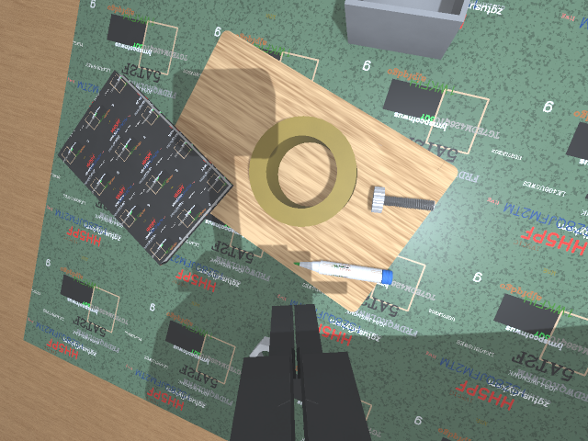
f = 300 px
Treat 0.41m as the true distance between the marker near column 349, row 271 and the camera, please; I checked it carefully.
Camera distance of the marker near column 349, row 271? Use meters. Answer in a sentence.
That's 0.41m.
